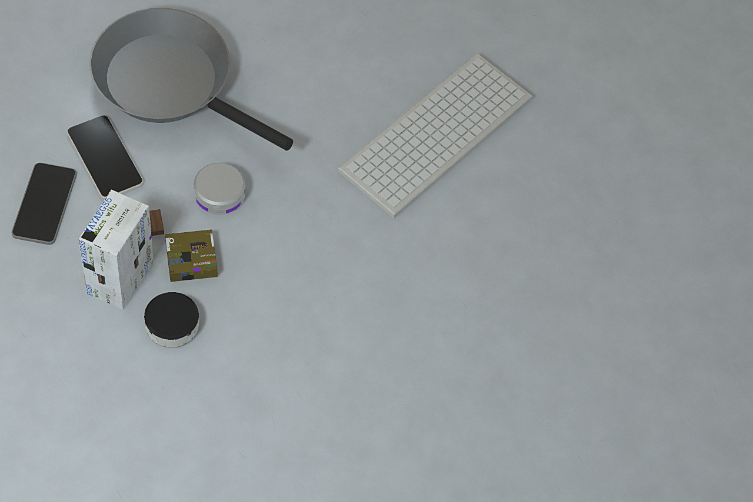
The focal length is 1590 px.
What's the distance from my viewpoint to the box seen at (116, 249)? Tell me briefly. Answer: 2.39 metres.
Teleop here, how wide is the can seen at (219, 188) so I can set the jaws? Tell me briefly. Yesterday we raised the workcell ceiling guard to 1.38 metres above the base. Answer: The can seen at (219, 188): about 0.08 metres.
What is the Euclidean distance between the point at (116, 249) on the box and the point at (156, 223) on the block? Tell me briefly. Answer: ~0.22 metres
